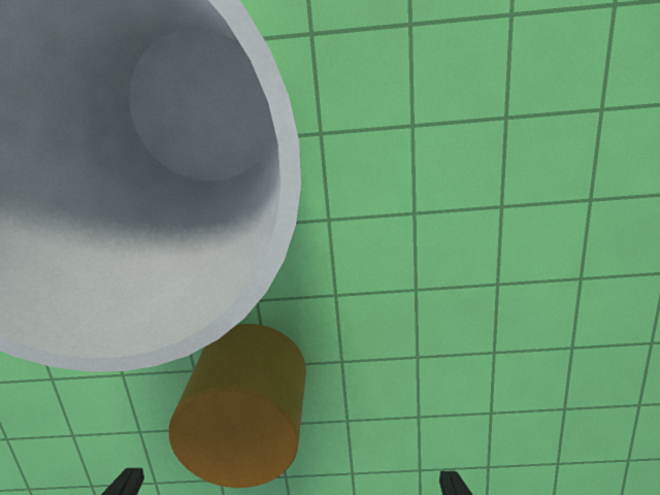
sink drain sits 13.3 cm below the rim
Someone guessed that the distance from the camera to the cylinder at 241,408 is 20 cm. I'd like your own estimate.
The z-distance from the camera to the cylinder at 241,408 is 14.4 cm.
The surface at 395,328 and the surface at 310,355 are 3.4 cm apart.
